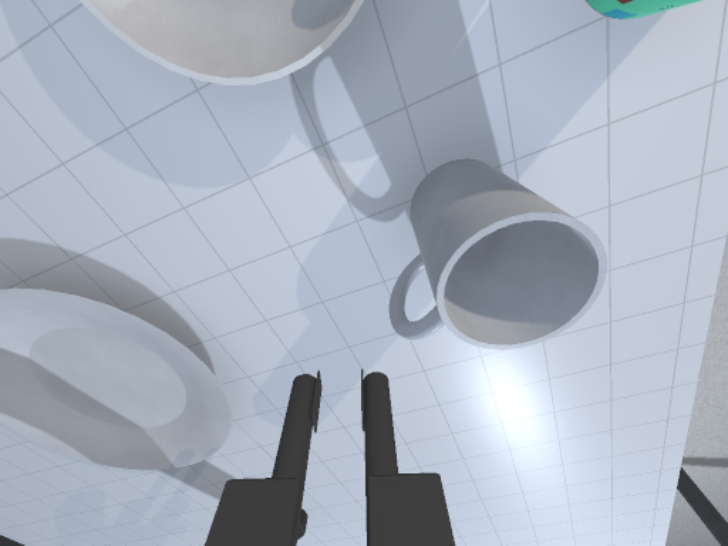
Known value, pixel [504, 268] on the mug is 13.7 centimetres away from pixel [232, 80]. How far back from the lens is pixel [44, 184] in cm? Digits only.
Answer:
16.1
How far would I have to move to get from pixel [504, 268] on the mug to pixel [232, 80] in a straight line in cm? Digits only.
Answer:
13.7
